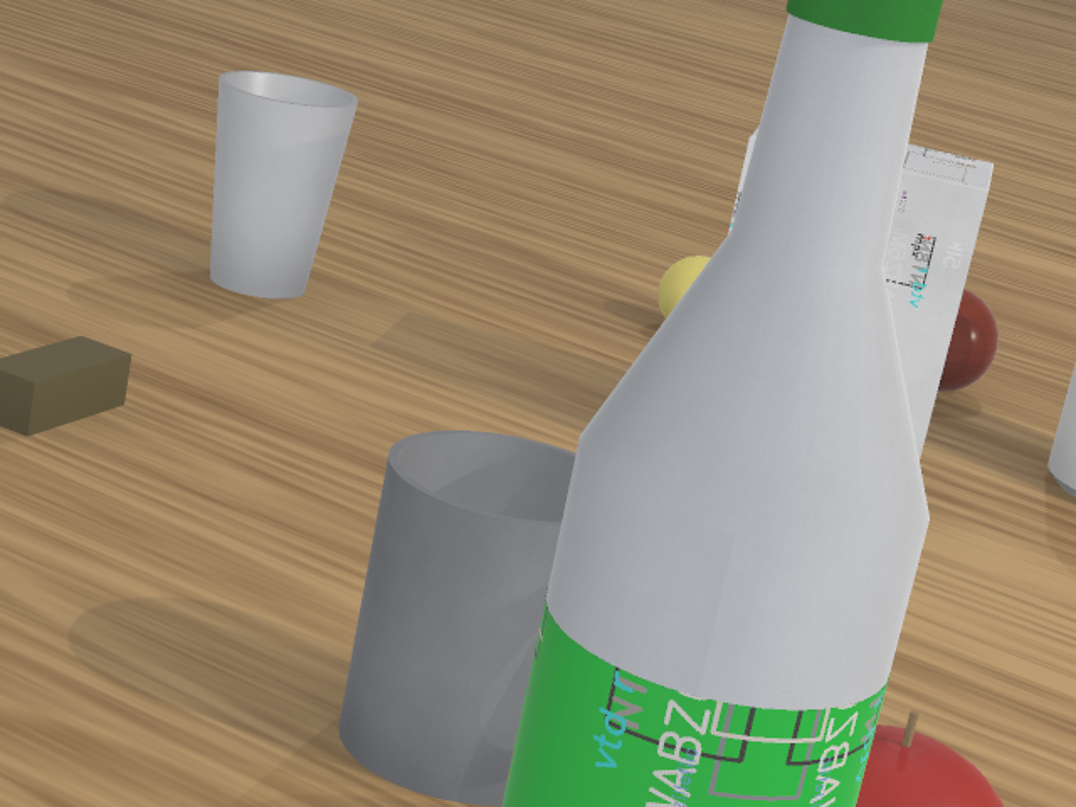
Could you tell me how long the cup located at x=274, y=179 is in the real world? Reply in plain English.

The overall length of the cup located at x=274, y=179 works out to 4.6 inches.

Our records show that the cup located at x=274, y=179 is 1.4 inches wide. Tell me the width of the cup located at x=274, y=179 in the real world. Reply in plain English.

Edge to edge, the cup located at x=274, y=179 spans 1.4 inches.

